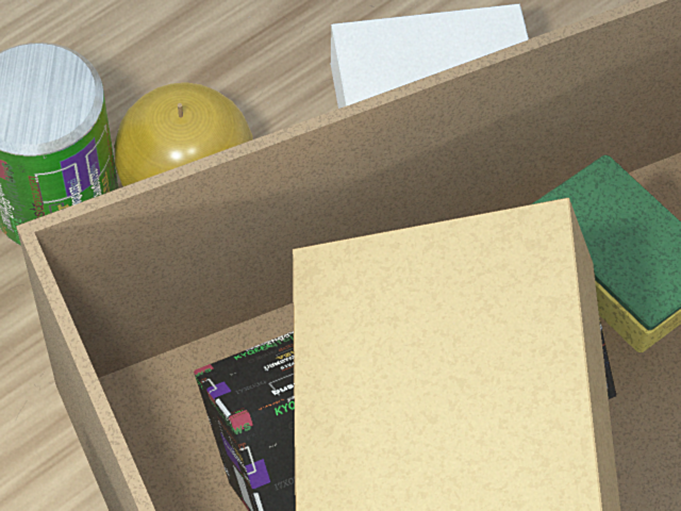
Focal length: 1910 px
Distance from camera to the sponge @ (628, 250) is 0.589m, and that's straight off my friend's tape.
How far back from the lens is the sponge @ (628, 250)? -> 0.589m
